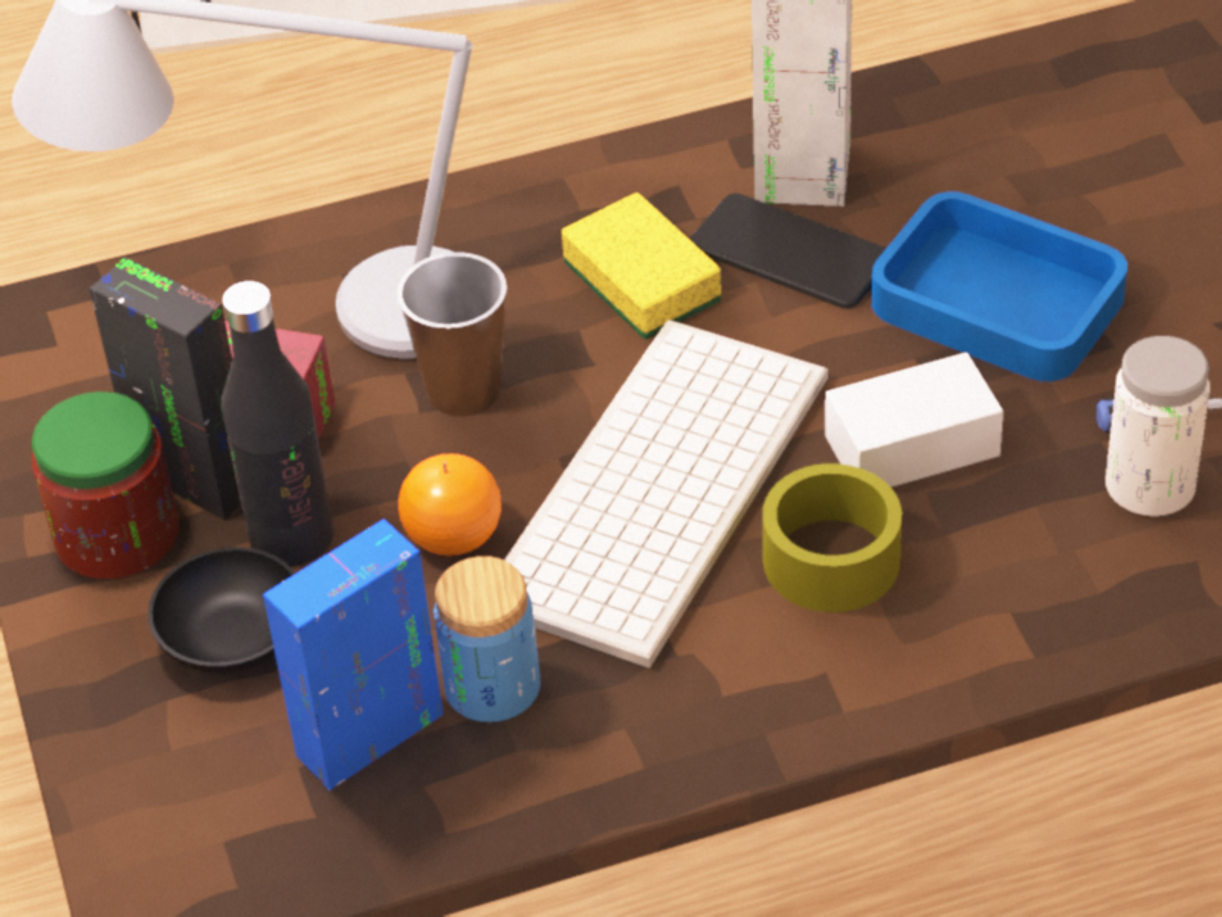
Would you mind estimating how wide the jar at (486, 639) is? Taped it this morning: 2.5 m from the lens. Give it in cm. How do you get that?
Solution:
Distance from the camera = 250.0 cm, as given
Opposite edges: (439, 644), (534, 633)
Size in pixels = sqrt((534 - 439)^2 + (644 - 633)^2) = 96 px
Focal length ≈ 2900 px
Real size = distance from the camera * size in pixels / focal length = 250.0 * 96 / 2900 = 8.3 cm
